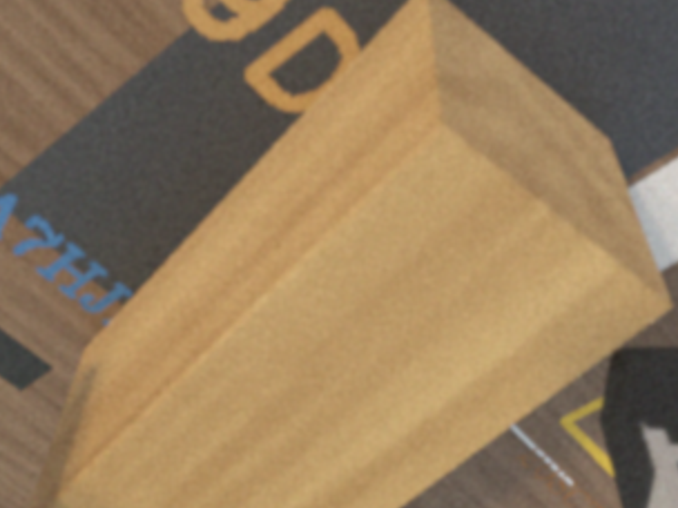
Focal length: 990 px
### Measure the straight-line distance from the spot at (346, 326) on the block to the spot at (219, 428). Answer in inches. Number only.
0.9

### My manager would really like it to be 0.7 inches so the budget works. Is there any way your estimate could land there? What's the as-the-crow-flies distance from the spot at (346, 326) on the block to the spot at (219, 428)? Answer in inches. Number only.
0.9

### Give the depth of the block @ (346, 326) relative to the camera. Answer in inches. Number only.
4.2

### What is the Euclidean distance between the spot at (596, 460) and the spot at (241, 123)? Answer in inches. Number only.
3.4

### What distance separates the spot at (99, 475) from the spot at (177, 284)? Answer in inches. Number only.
1.1

